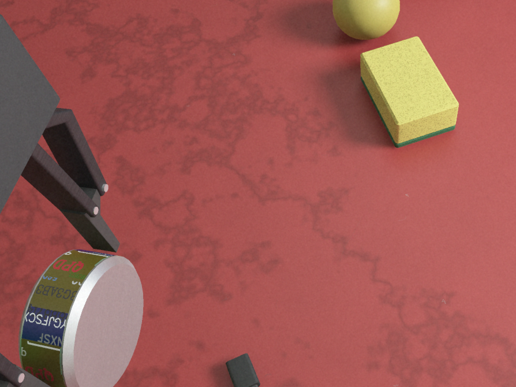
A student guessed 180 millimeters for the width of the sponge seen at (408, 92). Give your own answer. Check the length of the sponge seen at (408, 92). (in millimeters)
About 98 millimeters.
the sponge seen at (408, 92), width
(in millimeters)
About 67 millimeters.
